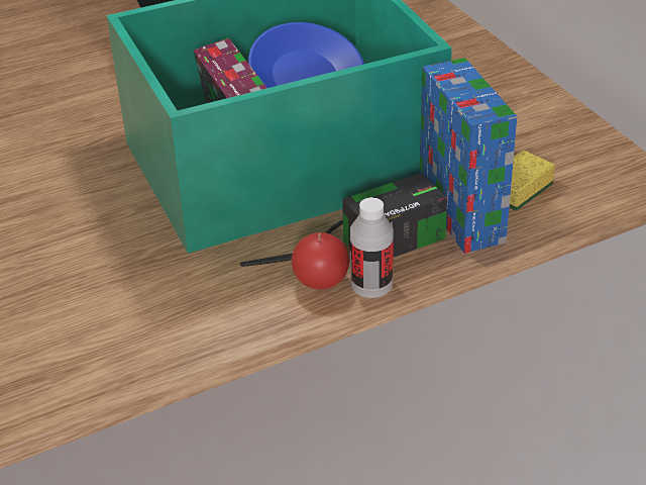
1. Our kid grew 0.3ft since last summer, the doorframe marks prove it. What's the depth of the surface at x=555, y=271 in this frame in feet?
8.4ft
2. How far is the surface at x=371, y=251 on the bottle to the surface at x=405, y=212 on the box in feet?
0.3ft
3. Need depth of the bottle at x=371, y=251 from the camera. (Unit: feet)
5ft
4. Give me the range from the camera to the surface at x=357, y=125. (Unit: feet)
5.4ft
